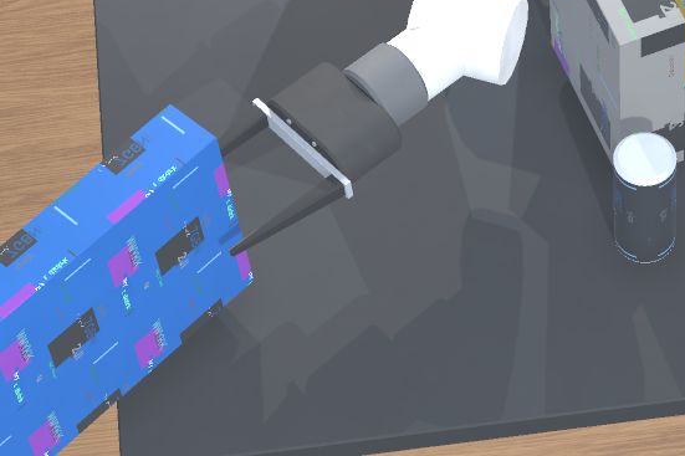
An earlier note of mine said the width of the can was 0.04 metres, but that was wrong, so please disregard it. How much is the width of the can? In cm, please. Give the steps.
Depth ≈ 258.4 cm
Edge pixels: (614, 197), (675, 197)
Apparent size = 675 − 614 = 61 px
Focal length ≈ 3070 px
Real size = depth × apparent size ÷ focal length = 258.4 × 61 ÷ 3070 = 5.1 cm
